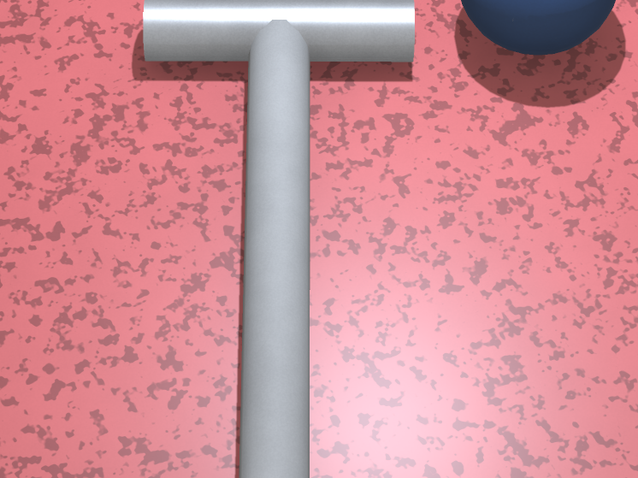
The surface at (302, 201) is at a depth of 79.1 centimetres.
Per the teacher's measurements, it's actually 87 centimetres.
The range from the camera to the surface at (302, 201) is 87 centimetres.
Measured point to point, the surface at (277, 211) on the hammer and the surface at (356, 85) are 10.1 centimetres apart.
